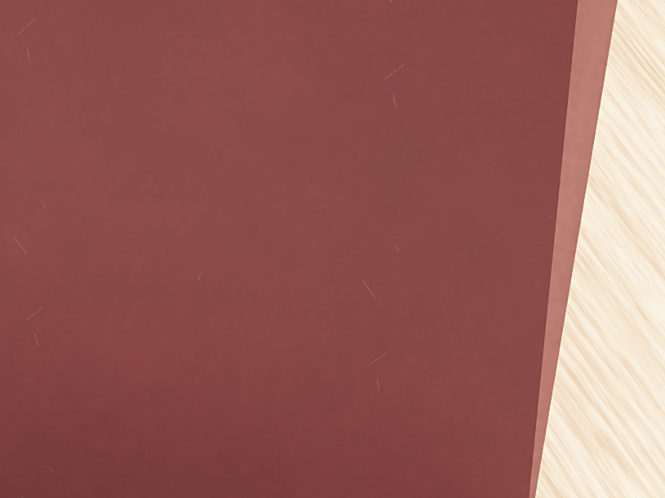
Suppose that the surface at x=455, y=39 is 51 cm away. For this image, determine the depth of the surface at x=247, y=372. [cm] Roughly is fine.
56

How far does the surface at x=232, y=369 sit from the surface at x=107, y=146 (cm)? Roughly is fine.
5

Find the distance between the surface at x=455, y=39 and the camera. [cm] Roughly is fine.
51

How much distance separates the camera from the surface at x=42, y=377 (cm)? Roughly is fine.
57

